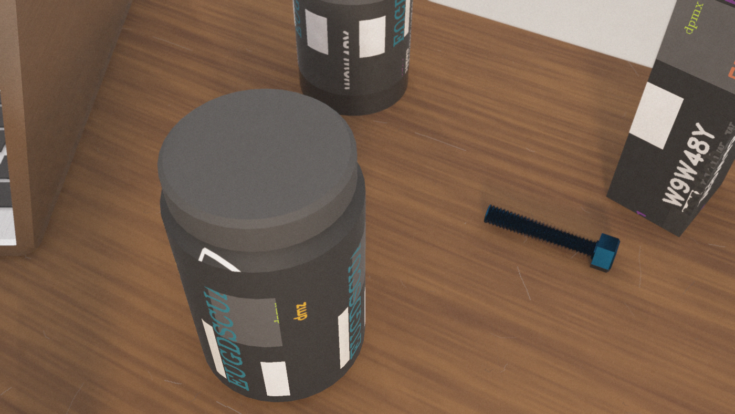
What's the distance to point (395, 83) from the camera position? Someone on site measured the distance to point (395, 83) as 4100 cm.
4100 cm can't be right. It looks like about 42.1 cm.
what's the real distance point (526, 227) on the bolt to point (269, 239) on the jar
16.6 cm
